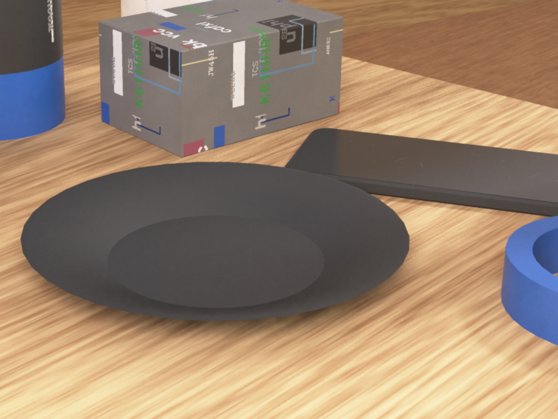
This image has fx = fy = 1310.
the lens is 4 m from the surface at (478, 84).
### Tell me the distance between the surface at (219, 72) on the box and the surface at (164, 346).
roughly 0.245 m

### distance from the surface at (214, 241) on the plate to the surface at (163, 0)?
roughly 0.322 m

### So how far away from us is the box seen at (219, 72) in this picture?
roughly 0.754 m

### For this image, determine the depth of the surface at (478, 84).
4 m

